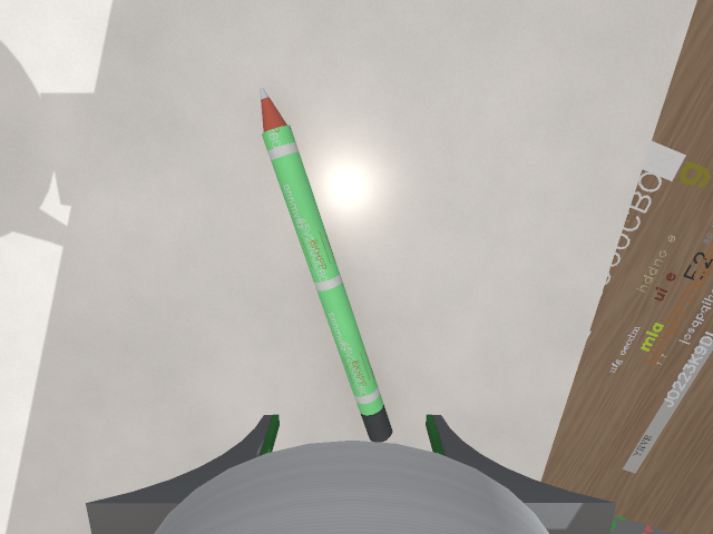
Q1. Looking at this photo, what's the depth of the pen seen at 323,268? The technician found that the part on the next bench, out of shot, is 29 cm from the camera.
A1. I'd say 15.3 cm.

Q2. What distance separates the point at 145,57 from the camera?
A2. About 14.4 cm.

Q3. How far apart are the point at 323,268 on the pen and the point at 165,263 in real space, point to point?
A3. The distance is about 6.6 cm.

